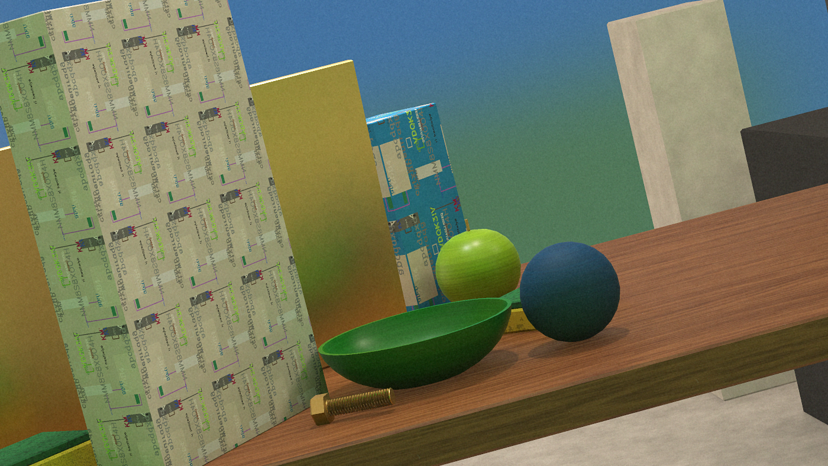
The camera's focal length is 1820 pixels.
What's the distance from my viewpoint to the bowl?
It's about 123 centimetres away.
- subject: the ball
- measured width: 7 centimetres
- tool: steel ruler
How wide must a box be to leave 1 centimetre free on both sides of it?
It works out to 9 centimetres.
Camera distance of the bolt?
It's 123 centimetres away.
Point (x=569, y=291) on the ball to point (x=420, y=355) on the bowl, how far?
I get 11 centimetres.
